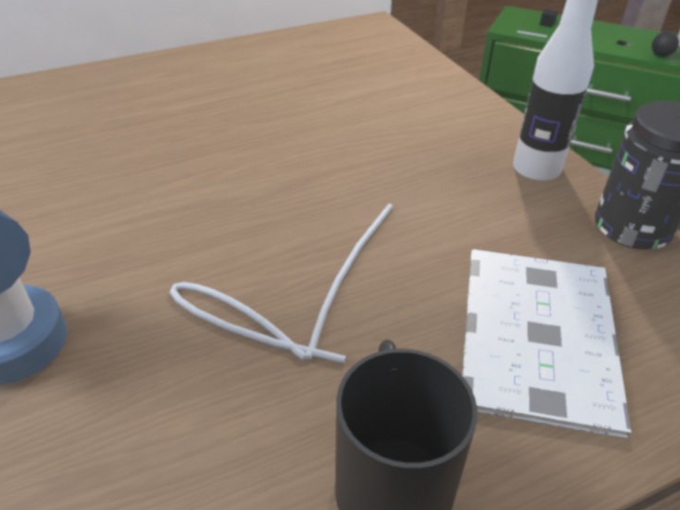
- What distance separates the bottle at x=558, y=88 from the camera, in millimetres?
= 689
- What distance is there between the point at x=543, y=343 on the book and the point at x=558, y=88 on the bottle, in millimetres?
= 296
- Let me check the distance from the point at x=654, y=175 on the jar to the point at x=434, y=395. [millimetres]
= 342
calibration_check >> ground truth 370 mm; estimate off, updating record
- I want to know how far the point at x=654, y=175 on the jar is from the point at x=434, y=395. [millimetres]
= 370
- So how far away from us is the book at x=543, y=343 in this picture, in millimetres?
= 608
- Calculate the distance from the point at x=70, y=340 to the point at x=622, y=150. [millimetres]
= 614
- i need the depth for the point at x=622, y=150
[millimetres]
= 686
